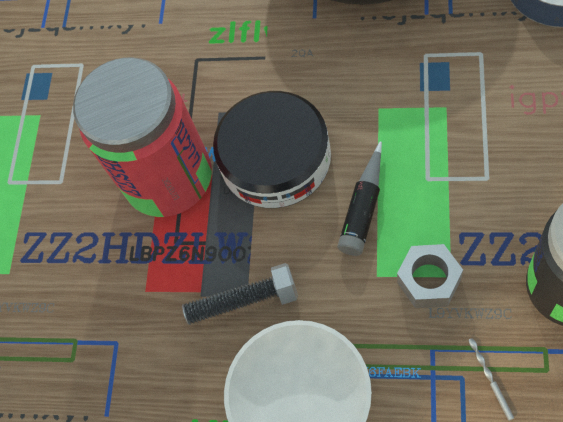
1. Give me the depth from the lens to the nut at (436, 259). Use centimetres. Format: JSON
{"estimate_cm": 56.7}
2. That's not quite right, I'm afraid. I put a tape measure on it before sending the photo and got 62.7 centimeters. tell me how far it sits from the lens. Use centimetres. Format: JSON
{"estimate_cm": 62.7}
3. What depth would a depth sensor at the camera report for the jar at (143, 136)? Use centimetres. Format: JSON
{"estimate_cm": 57.3}
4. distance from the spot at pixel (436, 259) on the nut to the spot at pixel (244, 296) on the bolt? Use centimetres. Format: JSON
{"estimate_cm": 15}
